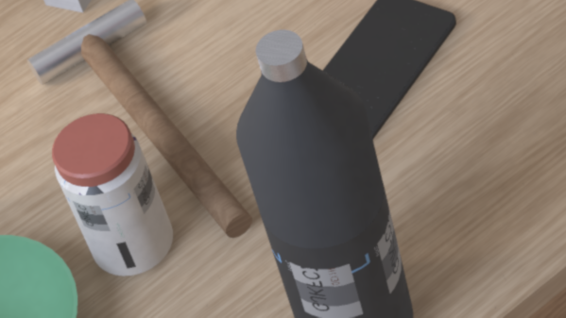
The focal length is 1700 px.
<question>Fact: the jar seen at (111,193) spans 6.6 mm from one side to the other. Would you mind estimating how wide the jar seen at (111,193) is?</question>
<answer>That 6.6 mm doesn't fit this picture. I'd estimate 6.6 centimeters.</answer>
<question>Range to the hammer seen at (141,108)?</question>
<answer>144.6 centimeters, roughly.</answer>
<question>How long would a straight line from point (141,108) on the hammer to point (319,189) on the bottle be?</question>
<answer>~37 centimeters</answer>
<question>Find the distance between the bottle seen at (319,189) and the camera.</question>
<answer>About 110.2 centimeters.</answer>
